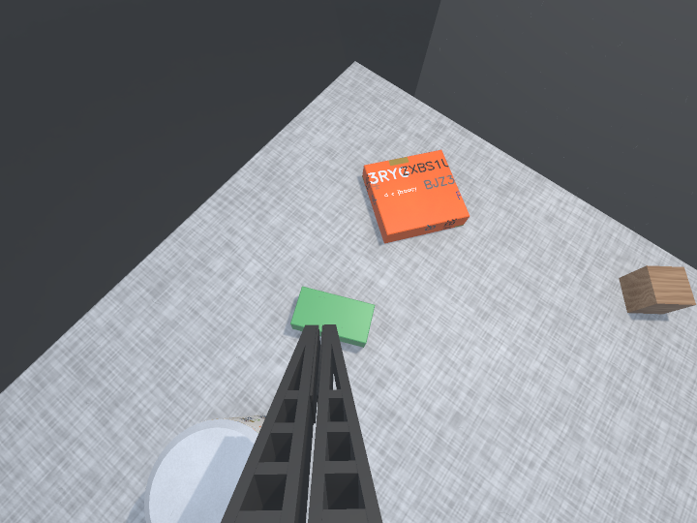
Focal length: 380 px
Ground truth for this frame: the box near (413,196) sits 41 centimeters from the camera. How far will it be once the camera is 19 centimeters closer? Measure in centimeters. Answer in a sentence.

That comes to 22 centimeters.

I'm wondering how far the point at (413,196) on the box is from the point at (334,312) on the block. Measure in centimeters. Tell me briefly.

15.5 centimeters

